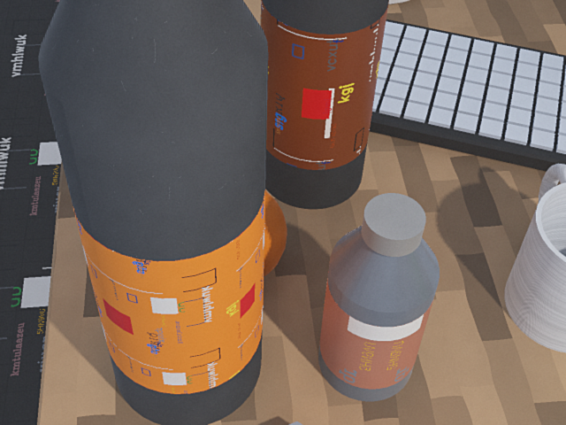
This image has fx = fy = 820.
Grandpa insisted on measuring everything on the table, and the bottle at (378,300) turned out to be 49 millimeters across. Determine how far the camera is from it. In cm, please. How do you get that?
Actual span ~ 4.9 cm (given)
Opposite edges: (326, 289), (431, 304)
Span in pixels = sqrt((431 - 326)**2 + (304 - 289)**2) = 106 px
Distance = focal length * actual span / span in pixels = 820 * 4.9 / 106 = 37.9 cm
